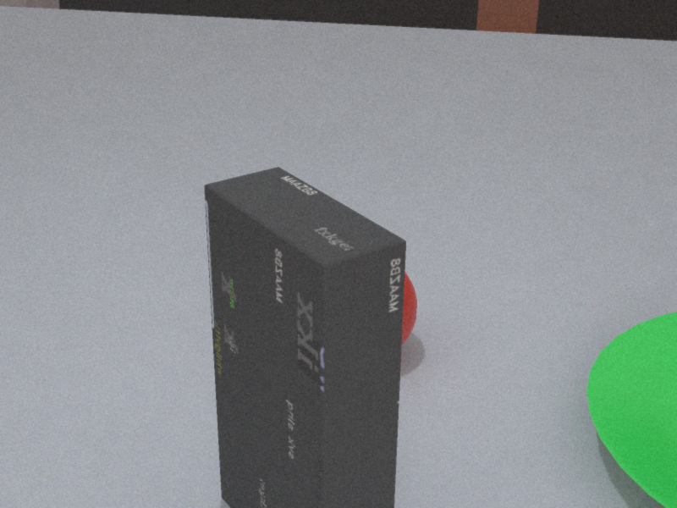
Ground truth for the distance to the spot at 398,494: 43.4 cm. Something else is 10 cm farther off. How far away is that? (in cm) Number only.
53.4
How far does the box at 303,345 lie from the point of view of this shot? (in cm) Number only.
33.1
